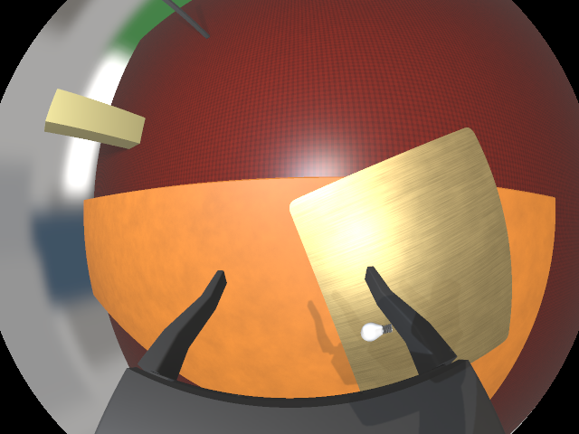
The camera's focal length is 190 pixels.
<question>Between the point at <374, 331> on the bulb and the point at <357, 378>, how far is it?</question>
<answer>13.1 centimeters</answer>
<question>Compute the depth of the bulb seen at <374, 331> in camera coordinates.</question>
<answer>21.3 centimeters</answer>
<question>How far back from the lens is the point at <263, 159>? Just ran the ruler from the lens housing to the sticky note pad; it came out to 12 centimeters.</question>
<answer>123.4 centimeters</answer>
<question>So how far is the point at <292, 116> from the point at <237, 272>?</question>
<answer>115.6 centimeters</answer>
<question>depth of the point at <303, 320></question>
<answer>27.2 centimeters</answer>
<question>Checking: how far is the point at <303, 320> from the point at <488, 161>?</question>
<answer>149.1 centimeters</answer>
